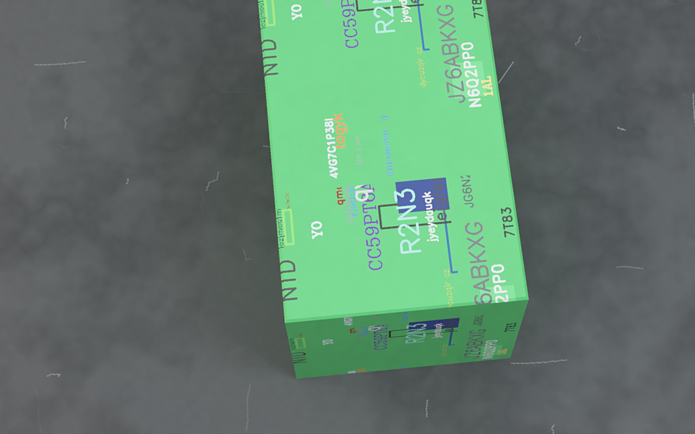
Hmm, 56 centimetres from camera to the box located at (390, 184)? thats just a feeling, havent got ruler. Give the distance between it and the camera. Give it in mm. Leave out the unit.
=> 486
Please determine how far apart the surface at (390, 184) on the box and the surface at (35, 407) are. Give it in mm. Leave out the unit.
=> 157
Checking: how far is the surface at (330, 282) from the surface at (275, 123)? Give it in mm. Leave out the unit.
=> 58
